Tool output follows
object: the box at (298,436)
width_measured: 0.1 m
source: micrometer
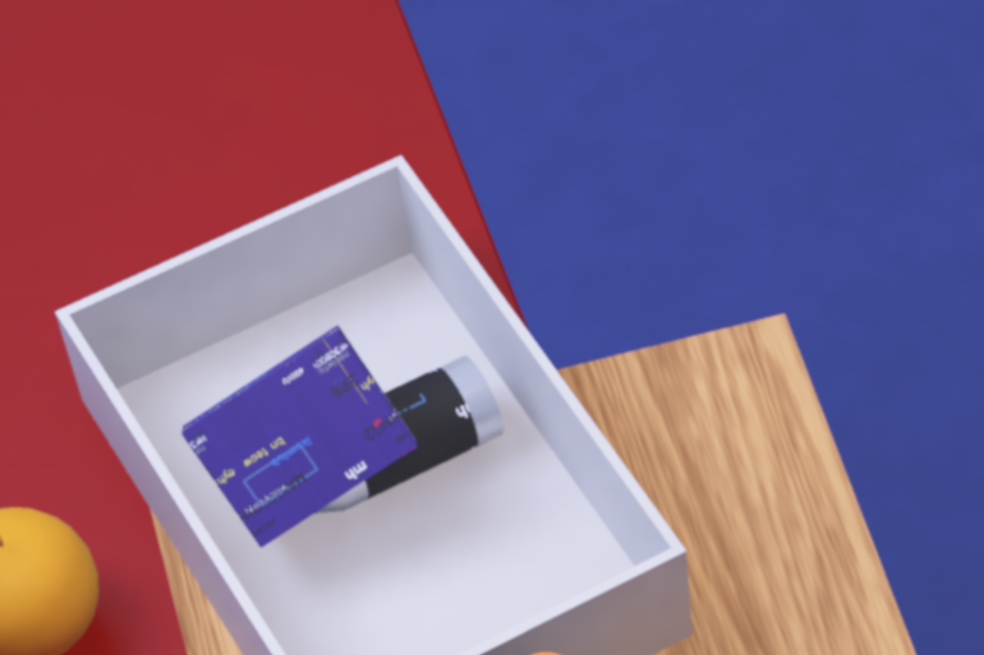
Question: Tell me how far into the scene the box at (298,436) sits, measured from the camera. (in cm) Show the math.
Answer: Actual size = 10.0 cm (given)
Opposite edges: (219, 489), (378, 383)
Size in the image = sqrt((378 - 219)^2 + (489 - 383)^2) = 191 px
Focal length: about 3610 px
Depth = focal length * actual size / size in the image = 3610 * 10.0 / 191 = 189.0 cm
